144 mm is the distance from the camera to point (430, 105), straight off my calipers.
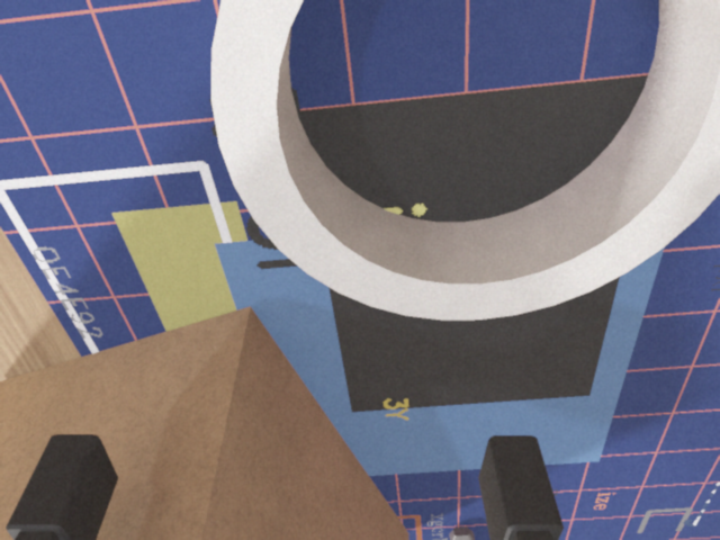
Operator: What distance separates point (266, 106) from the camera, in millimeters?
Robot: 114
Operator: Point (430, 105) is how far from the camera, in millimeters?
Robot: 144
